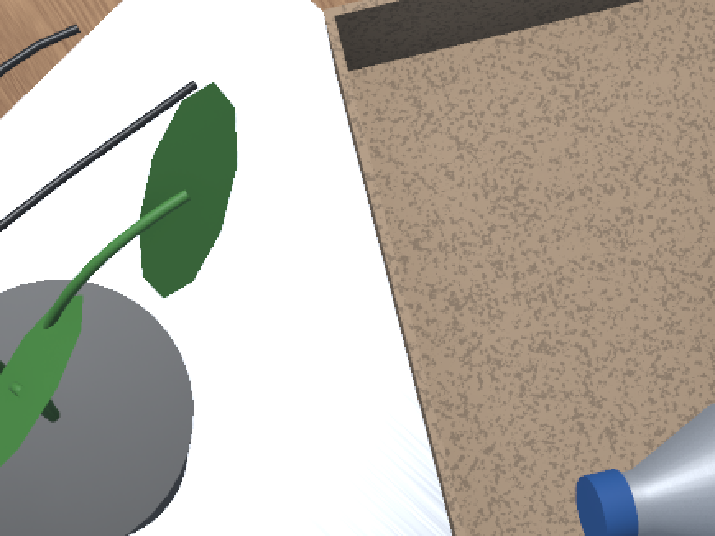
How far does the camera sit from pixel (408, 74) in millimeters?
878

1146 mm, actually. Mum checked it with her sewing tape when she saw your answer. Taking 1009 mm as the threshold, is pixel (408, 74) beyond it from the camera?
yes

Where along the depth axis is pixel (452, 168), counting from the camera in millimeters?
1130

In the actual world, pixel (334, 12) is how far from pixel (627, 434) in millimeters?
297

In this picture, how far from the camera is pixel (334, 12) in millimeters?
1058

